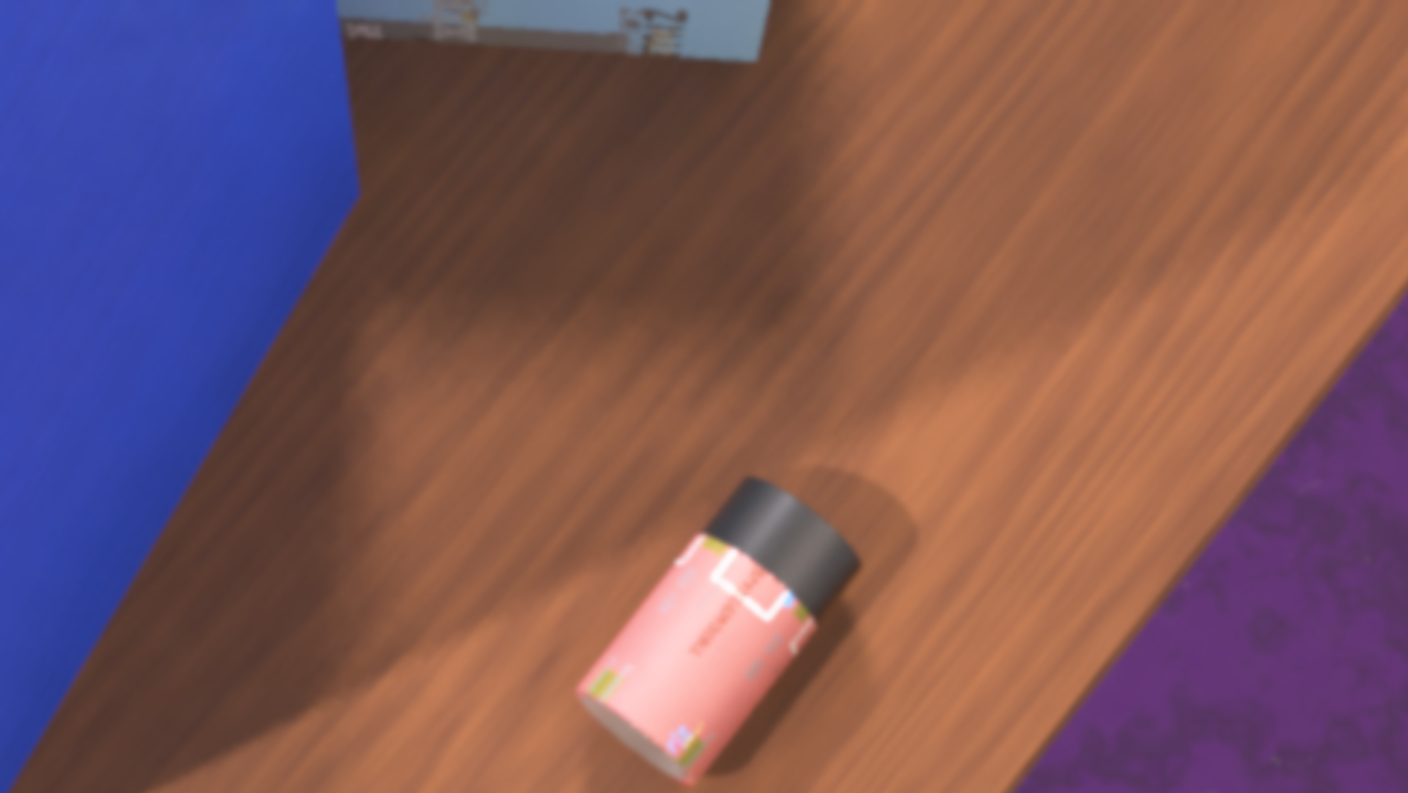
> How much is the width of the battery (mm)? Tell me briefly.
The true width of the battery is 31mm.
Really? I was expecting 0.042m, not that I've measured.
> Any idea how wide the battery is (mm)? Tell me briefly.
The true width of the battery is 31mm.
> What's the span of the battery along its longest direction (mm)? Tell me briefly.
Along its longest axis, the battery measures 65mm.
